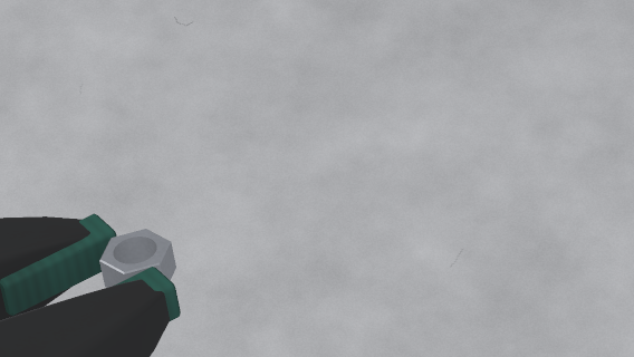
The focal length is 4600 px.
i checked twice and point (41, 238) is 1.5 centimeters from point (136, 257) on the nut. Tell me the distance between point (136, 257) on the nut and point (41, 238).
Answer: 1.5 centimeters
